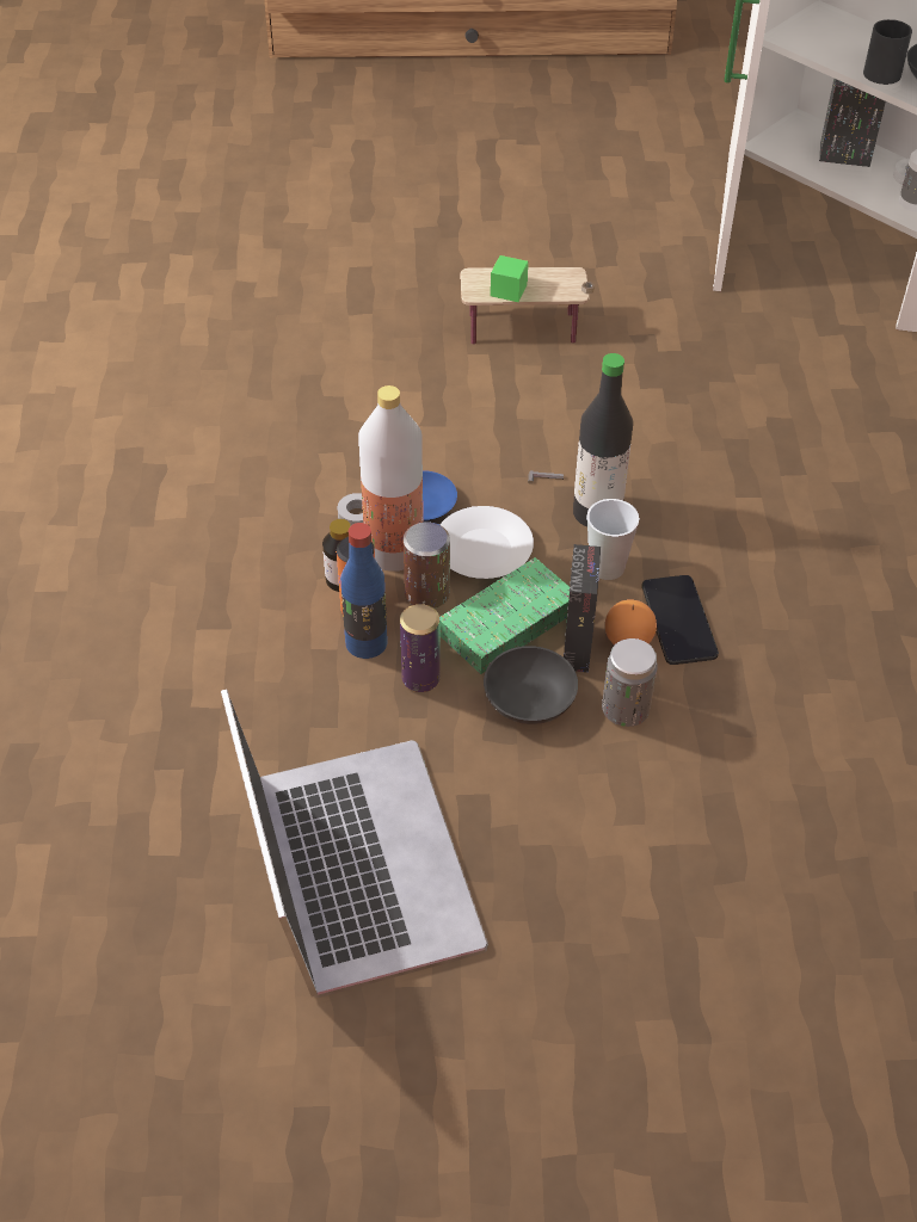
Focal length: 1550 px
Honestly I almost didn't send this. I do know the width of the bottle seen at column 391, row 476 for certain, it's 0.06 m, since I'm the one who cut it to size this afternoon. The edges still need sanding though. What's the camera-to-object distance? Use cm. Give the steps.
Actual size ≈ 6.0 cm, as given
Edge pixels: (361, 480), (421, 476)
Size in pixels = sqrt((421 - 361)^2 + (480 - 476)^2) = 60 px
Depth = focal length * actual size / size in pixels = 1550 * 6.0 / 60 = 155.0 cm
